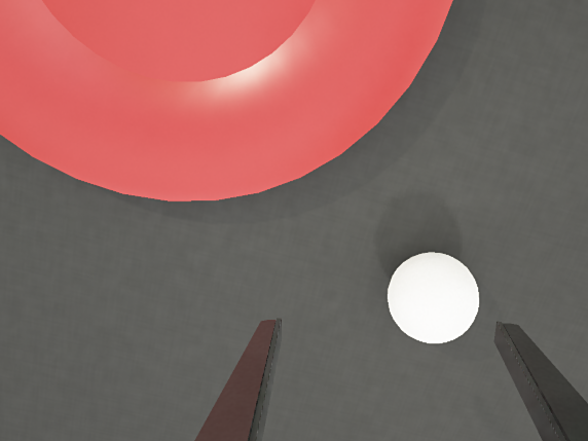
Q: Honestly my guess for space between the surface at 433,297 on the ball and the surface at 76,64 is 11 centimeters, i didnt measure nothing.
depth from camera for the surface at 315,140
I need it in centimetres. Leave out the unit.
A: 16.6
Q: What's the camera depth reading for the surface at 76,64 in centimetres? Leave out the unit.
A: 17
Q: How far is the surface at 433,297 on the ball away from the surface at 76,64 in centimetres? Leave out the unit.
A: 13.8
